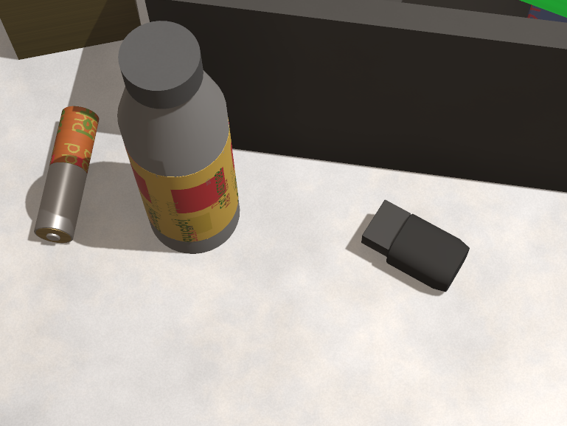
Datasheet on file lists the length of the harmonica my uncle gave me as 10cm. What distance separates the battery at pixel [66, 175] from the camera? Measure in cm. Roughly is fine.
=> 51
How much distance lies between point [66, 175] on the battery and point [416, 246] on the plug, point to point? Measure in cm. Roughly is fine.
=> 17
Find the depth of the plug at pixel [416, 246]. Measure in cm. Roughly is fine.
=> 49
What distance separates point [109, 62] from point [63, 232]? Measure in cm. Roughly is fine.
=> 10
